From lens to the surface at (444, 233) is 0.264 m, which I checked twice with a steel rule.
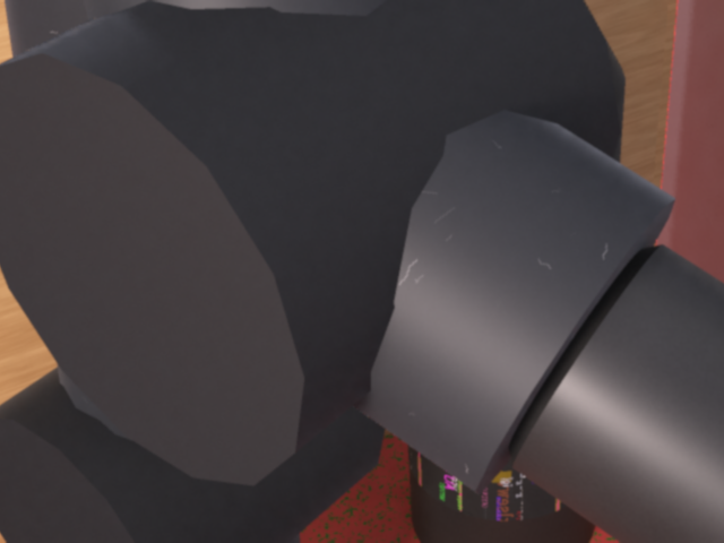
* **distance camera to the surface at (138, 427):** 0.306 m.
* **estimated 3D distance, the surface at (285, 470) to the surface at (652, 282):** 0.215 m.
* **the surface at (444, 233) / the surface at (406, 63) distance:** 0.034 m.
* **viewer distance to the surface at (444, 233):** 0.264 m.
